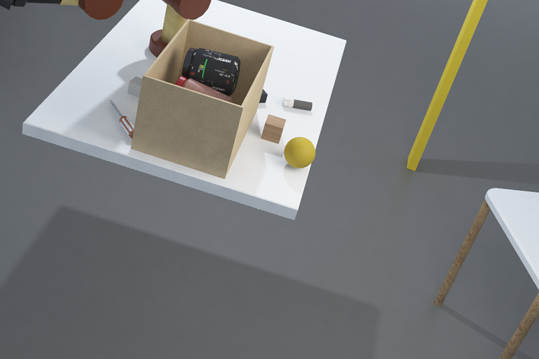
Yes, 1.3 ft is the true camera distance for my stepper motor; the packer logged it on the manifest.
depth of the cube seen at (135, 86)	6 ft
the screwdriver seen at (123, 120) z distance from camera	5 ft
